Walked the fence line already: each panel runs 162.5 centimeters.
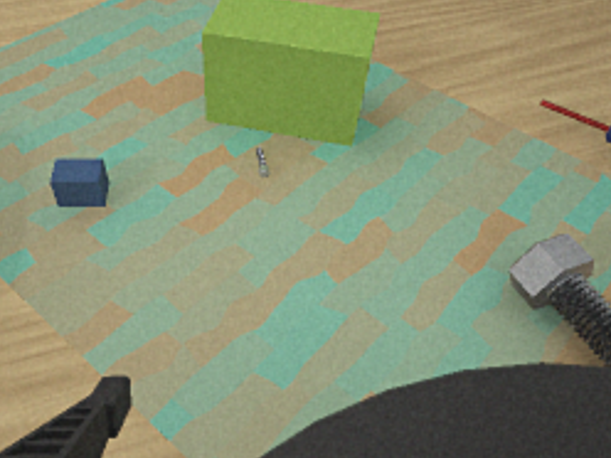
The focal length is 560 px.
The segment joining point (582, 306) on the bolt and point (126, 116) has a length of 28.2 centimeters.
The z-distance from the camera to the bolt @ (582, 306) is 26.5 centimeters.
